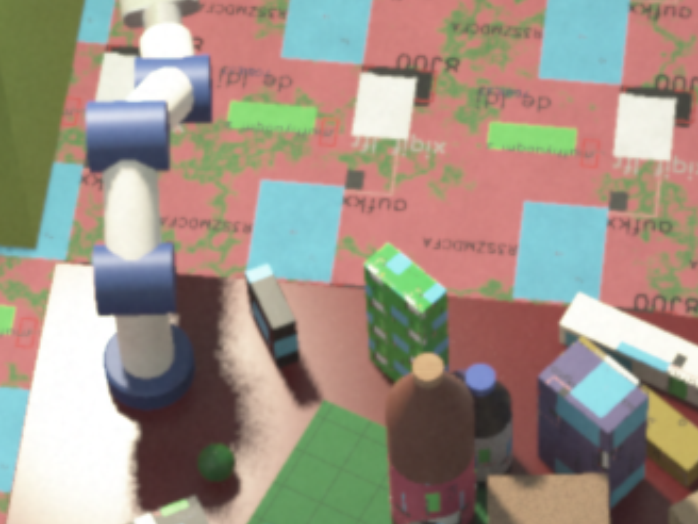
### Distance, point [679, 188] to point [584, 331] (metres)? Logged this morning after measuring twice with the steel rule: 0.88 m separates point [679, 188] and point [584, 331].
0.88

